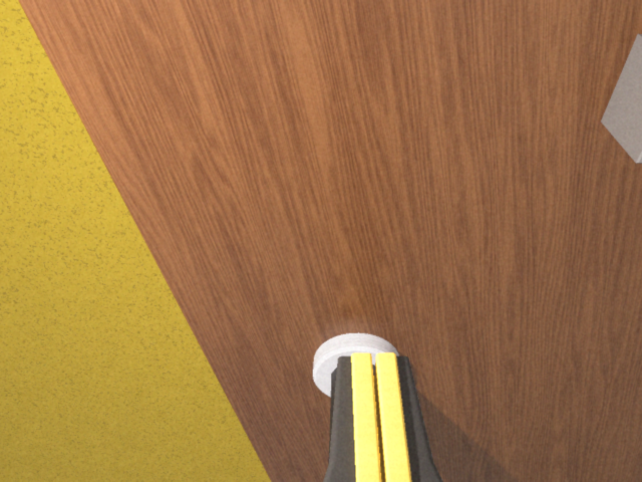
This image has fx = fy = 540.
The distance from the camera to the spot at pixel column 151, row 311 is 1590 millimetres.
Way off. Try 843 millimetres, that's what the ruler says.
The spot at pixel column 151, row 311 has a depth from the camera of 843 millimetres.
